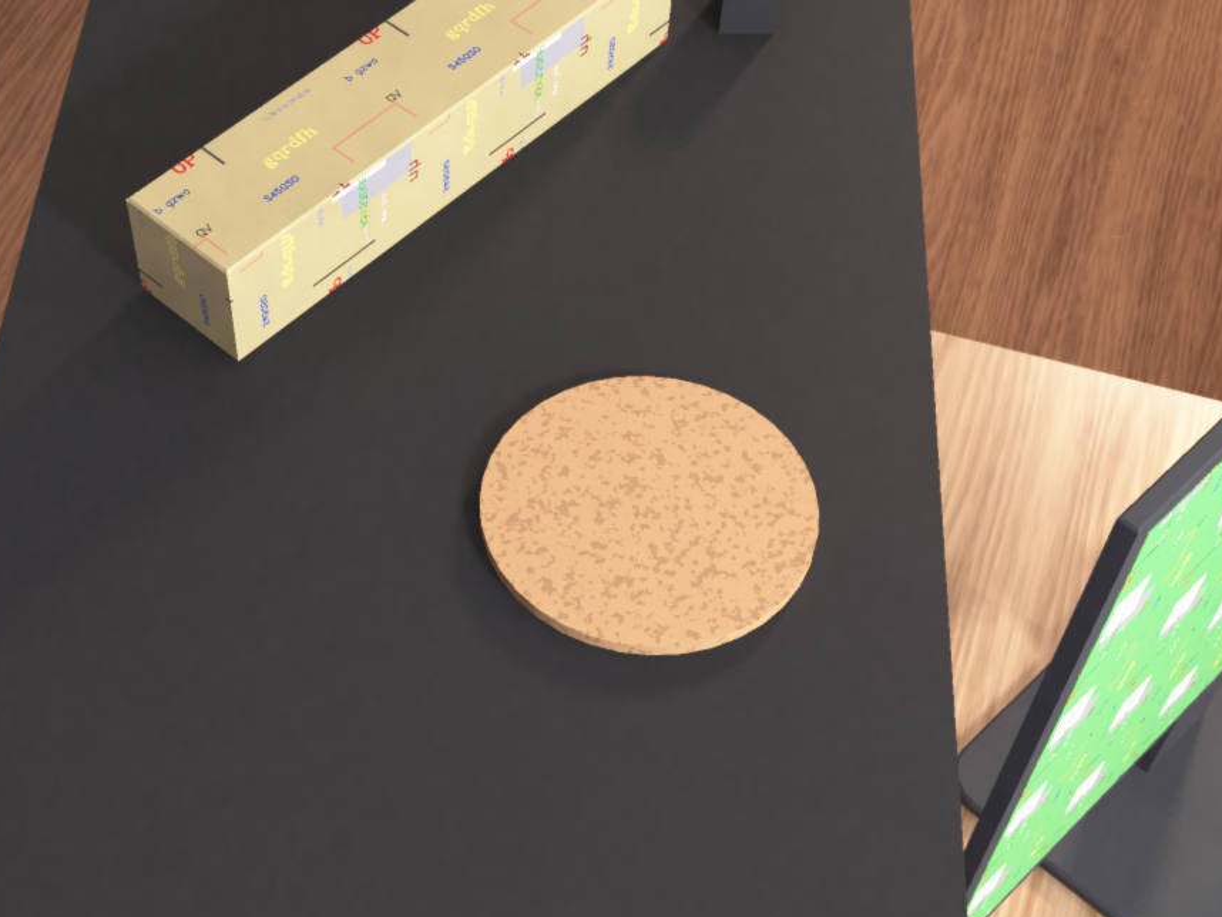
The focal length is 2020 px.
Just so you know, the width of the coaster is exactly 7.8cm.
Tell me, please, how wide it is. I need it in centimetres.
7.8
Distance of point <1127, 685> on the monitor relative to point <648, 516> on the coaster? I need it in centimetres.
26.3
